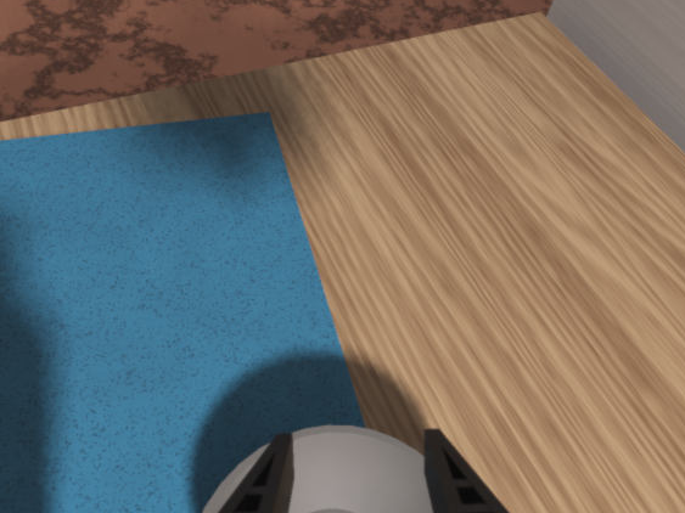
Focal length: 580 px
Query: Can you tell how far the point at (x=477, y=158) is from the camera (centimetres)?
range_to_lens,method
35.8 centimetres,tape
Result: 35.8 centimetres
